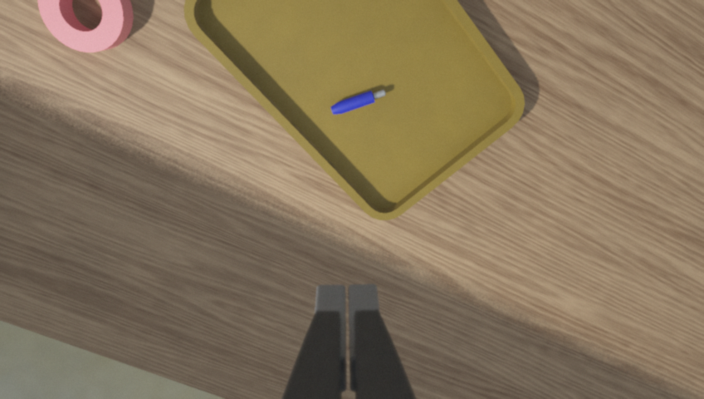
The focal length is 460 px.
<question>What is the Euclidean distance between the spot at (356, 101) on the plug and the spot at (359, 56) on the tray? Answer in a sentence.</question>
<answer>My estimate is 3.8 centimetres.</answer>
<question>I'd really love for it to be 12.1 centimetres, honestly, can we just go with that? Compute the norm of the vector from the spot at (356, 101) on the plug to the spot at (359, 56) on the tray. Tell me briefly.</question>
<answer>Roughly 3.8 centimetres.</answer>
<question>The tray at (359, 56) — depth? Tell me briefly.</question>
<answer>38.7 centimetres from the camera.</answer>
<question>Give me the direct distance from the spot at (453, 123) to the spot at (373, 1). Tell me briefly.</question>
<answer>Roughly 12.5 centimetres.</answer>
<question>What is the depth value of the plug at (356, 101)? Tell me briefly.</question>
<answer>Estimated at 39.2 centimetres.</answer>
